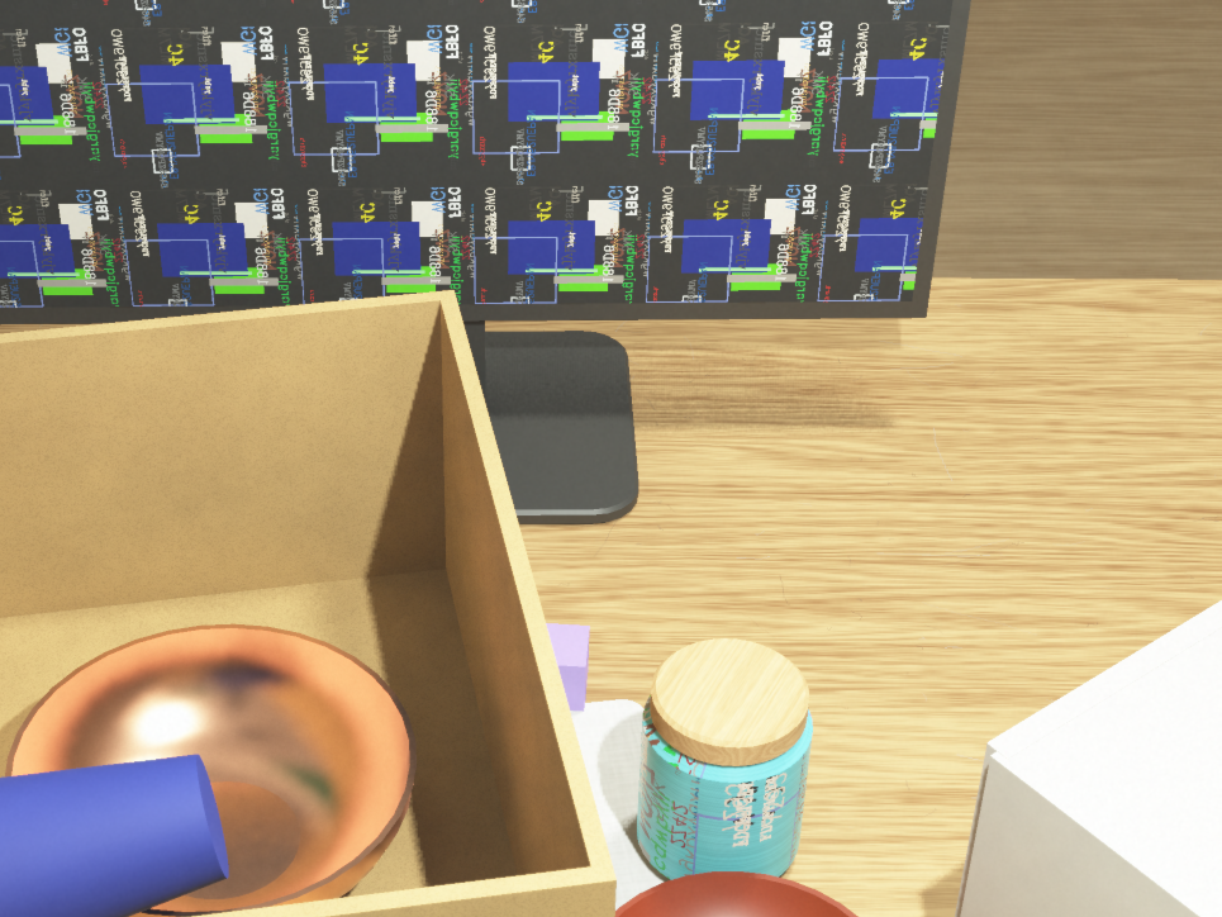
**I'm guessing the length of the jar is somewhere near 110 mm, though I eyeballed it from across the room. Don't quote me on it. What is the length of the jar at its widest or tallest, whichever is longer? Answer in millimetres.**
About 102 mm.

